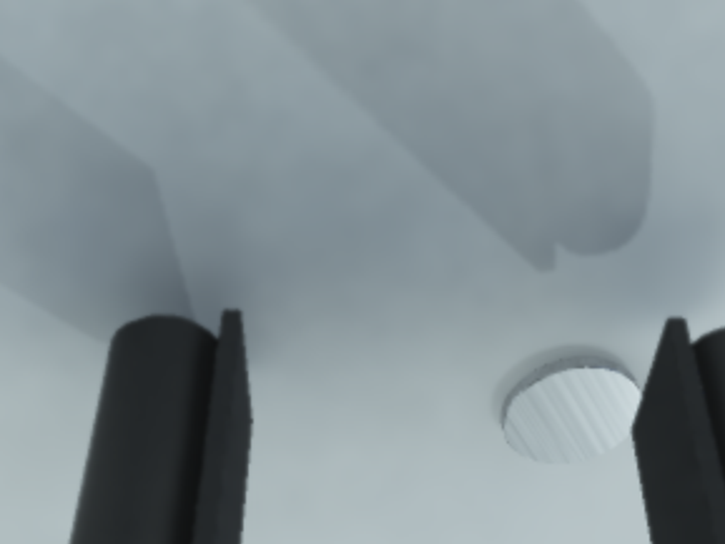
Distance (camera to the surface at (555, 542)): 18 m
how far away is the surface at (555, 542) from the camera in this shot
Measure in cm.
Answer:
18 m can't be right. It looks like about 17.7 cm.
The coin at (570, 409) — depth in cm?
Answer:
15.5 cm
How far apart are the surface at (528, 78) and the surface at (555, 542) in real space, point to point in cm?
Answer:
8.3 cm
